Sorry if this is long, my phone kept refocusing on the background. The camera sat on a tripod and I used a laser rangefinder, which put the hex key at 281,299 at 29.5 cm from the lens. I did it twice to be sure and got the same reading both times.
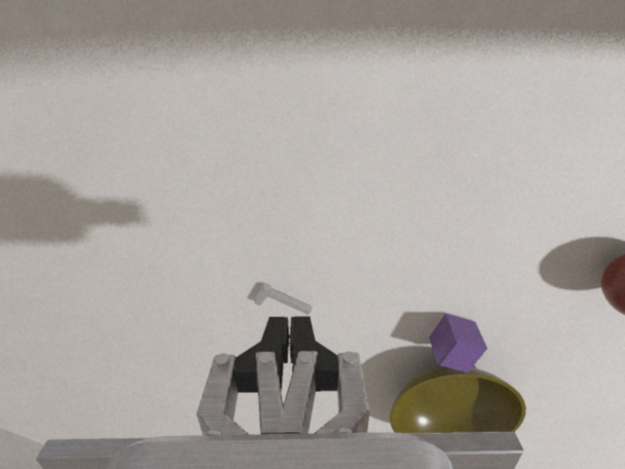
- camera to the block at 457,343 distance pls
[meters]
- 0.274 m
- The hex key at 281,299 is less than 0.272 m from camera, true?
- no
